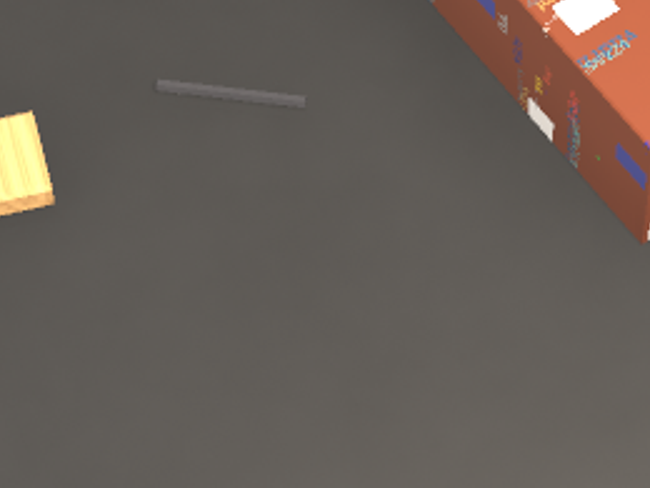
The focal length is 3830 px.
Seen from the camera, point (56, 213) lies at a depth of 119.5 cm.
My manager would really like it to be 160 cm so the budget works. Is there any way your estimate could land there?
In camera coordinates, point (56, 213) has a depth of 119.5 cm.
